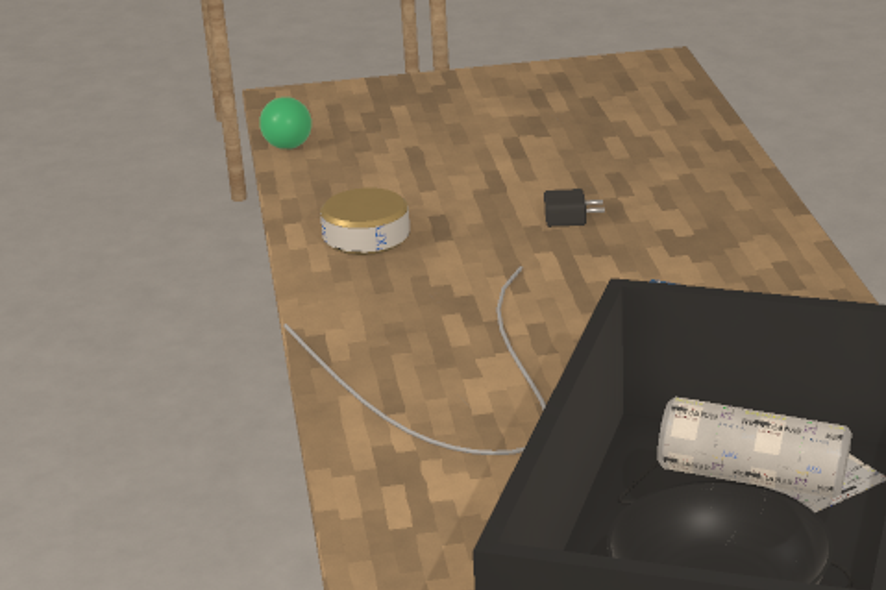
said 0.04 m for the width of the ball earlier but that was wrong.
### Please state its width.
Around 0.05 m

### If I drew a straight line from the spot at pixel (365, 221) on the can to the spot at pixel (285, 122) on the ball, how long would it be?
Around 0.26 m

